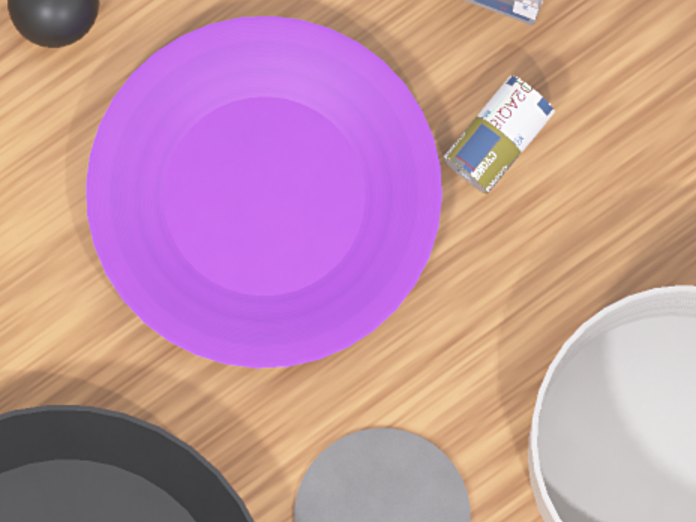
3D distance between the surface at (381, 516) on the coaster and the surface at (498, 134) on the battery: 0.23 m
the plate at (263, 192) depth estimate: 2.4 m
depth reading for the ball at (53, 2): 2.37 m
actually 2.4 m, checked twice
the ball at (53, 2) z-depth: 2.4 m
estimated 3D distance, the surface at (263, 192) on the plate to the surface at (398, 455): 0.17 m
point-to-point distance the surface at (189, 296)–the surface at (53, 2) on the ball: 0.19 m
